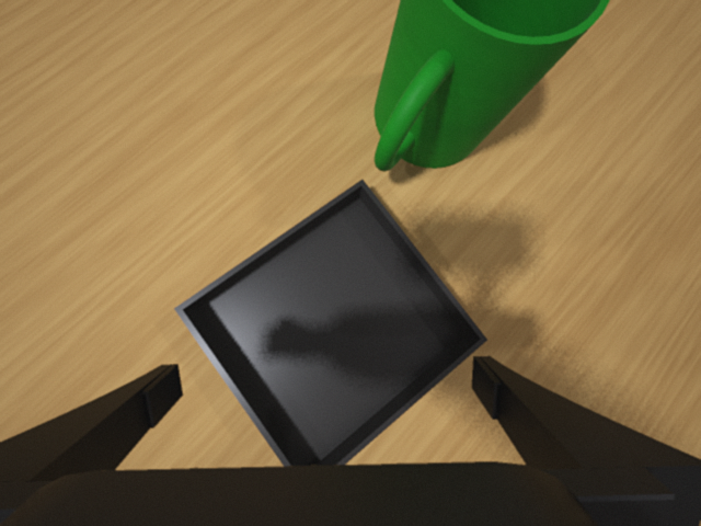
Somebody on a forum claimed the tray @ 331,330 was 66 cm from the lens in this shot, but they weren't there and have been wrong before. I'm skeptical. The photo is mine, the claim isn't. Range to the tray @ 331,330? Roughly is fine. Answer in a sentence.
That's 17 cm.
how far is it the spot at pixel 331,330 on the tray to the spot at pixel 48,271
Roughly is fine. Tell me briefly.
16 cm or so.
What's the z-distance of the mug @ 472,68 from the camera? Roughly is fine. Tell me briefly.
Estimated at 11 cm.
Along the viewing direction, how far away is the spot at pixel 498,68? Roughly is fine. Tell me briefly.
11 cm or so.
